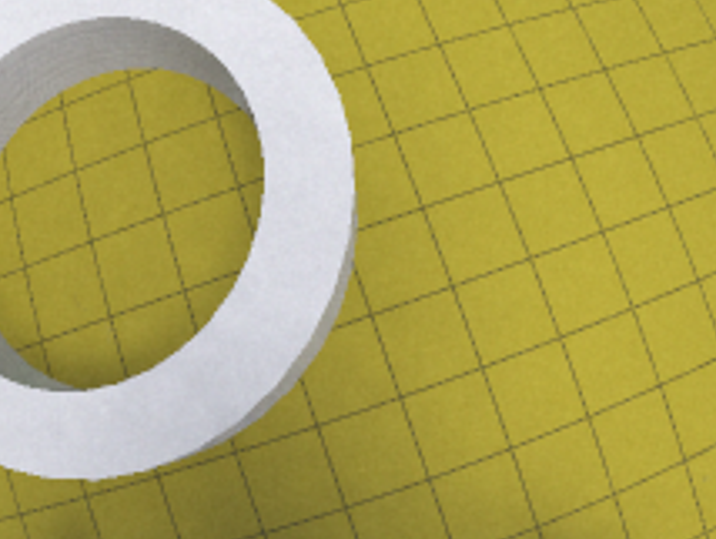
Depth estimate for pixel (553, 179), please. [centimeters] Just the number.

14.2

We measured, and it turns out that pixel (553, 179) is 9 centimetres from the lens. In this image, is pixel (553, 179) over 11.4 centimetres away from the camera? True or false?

false

